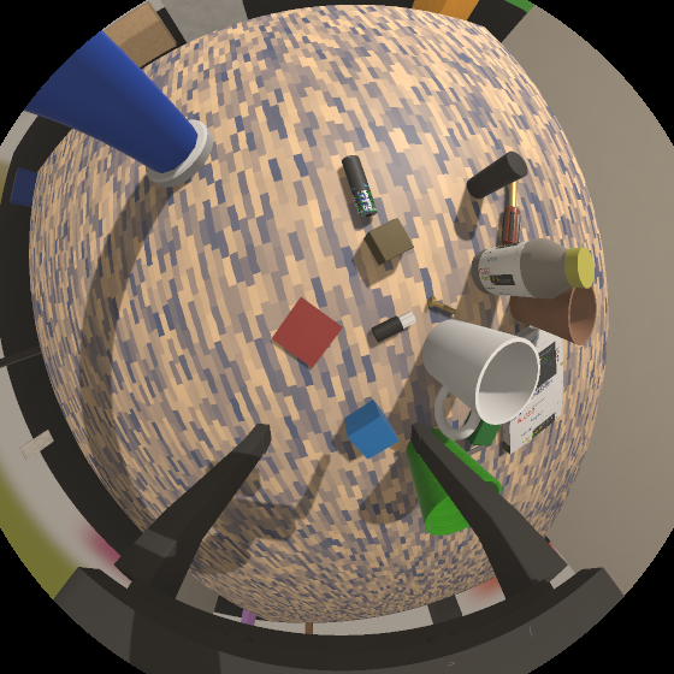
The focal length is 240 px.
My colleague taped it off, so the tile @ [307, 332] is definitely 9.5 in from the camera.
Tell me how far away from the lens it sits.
9.5 in

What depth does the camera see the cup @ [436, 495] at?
6.8 in

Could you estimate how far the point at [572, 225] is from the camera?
9.1 in

